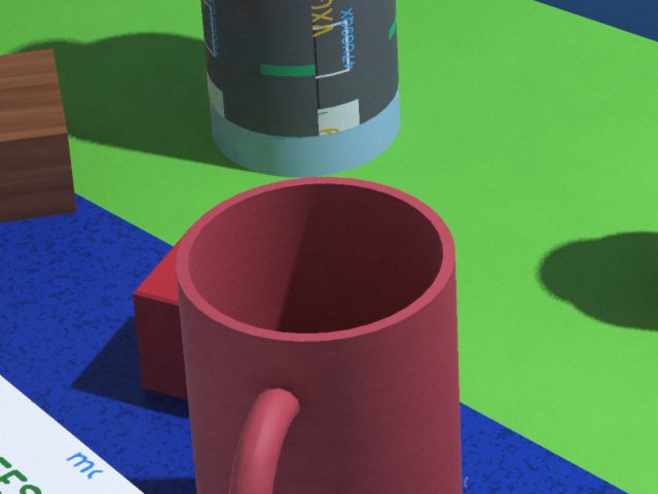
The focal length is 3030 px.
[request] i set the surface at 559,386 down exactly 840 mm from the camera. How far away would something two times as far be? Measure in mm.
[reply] 1680
